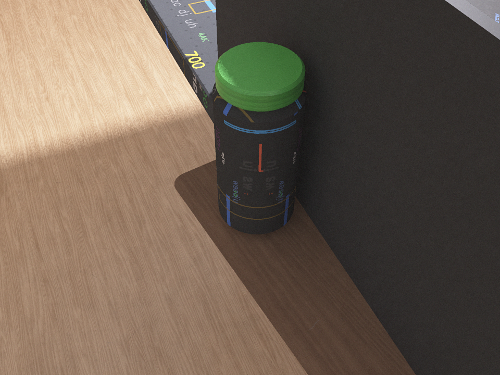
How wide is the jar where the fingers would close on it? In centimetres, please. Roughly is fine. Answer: About 6 cm
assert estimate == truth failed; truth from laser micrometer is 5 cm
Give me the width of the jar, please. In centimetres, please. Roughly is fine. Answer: 5 cm
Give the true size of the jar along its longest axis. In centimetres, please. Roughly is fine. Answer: About 12 cm
